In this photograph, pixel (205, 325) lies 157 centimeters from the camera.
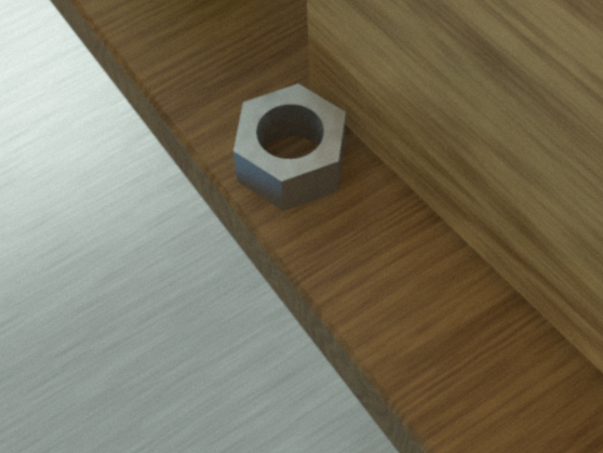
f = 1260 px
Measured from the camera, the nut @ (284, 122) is 61 centimeters away.
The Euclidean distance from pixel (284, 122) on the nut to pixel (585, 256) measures 18 centimeters.
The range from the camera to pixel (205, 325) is 157 centimeters.
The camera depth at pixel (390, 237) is 59 centimeters.
